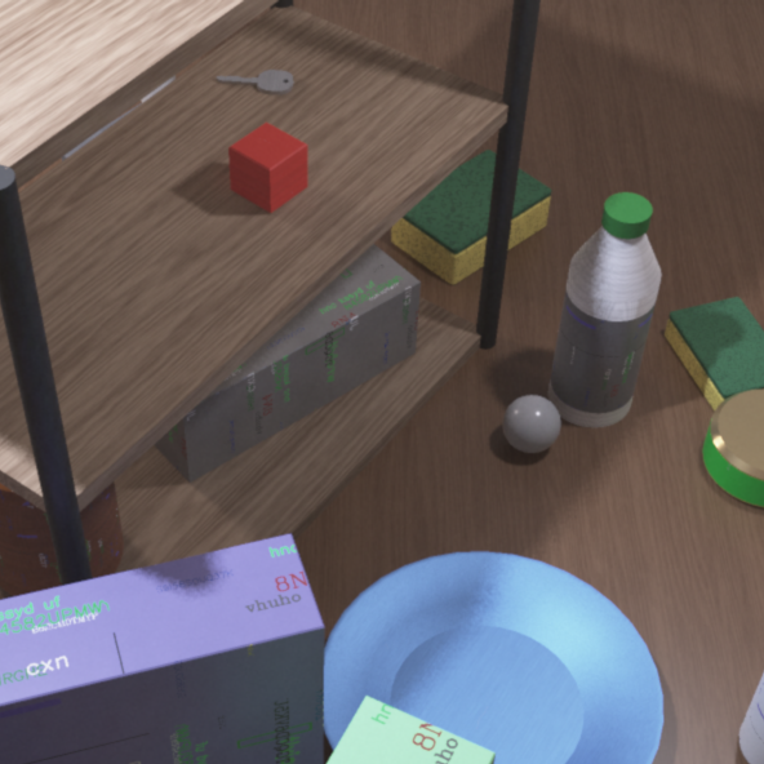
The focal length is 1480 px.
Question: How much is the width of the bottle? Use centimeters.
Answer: Approx. 5.7 cm.

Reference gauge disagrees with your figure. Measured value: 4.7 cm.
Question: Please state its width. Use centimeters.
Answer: 4.7 cm.

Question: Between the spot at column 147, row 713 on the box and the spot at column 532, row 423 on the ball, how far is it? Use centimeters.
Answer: Approx. 32.9 cm.

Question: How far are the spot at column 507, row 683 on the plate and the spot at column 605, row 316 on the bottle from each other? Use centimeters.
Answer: Approx. 20.5 cm.

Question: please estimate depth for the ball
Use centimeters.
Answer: Approx. 82.3 cm.

